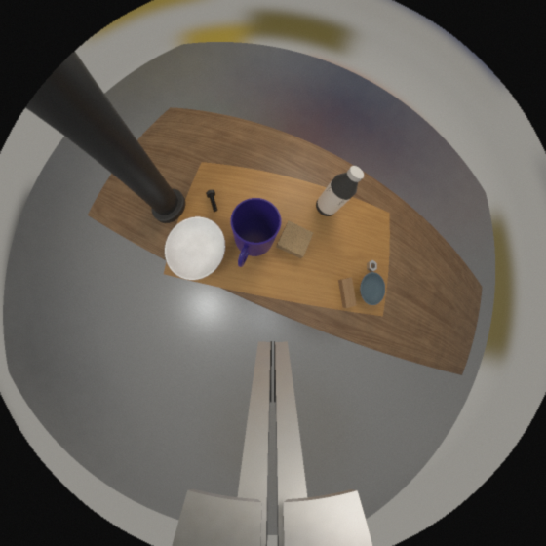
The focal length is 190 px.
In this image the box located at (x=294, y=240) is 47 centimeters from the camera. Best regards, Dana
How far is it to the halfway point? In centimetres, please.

23.5 centimeters

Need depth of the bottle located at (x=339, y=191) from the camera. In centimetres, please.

38.5 centimeters

